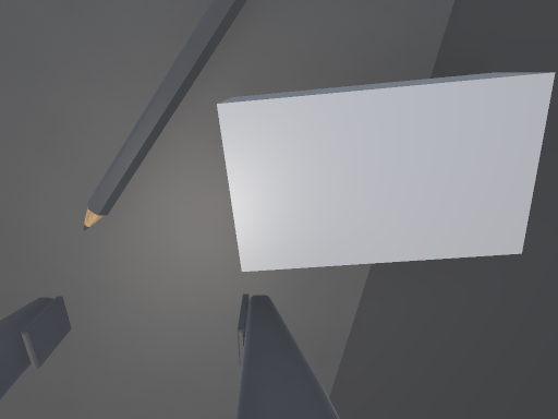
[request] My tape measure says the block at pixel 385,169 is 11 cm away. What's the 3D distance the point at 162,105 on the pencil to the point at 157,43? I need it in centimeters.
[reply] 2.3 cm
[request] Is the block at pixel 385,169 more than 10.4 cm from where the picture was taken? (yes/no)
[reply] yes
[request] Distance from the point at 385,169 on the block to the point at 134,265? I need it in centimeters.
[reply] 11.9 cm
